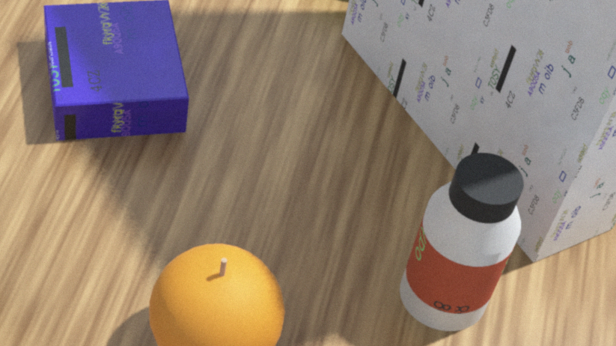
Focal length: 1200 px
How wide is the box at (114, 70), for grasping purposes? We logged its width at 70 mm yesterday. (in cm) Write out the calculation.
True size = 7.0 cm (from the question)
No estimate is needed, so the answer is 7.0 cm.
